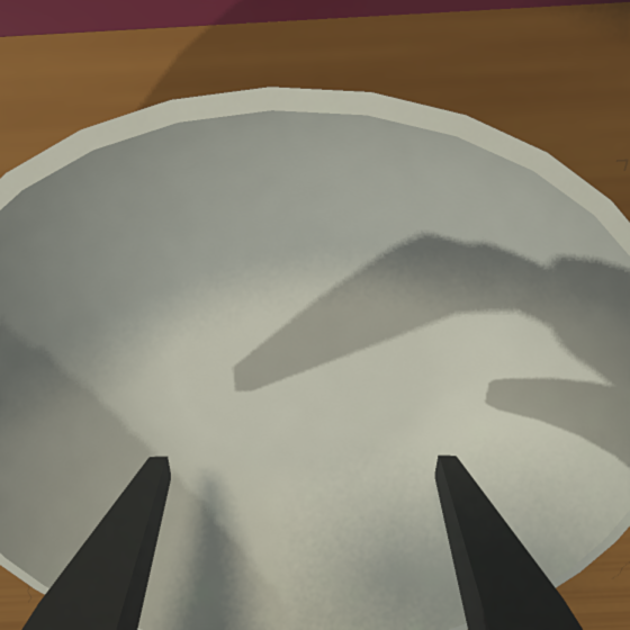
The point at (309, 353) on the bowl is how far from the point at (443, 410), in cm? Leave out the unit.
4
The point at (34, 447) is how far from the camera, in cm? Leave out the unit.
13.6
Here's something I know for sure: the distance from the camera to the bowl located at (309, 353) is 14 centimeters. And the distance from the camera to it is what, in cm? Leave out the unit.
14
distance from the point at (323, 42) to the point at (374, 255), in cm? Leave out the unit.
4.3
